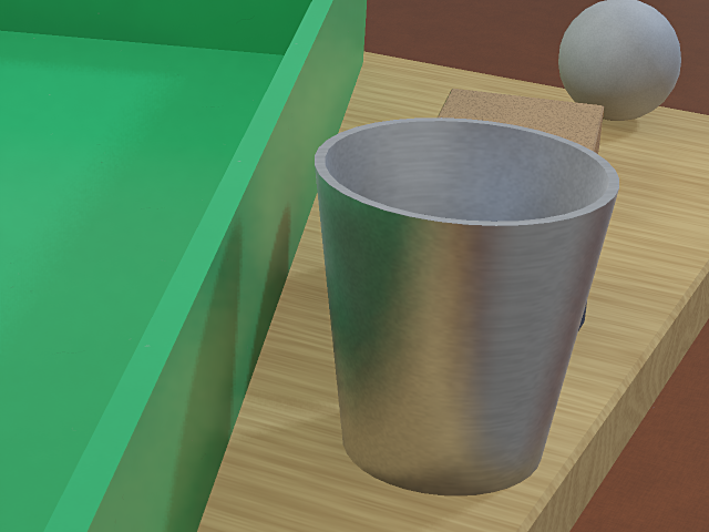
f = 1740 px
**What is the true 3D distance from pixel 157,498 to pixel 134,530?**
0.026 metres

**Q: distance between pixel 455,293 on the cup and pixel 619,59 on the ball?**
0.351 metres

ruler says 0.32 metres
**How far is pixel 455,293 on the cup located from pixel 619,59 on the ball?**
0.32 metres

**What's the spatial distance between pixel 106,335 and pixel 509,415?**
0.14 metres

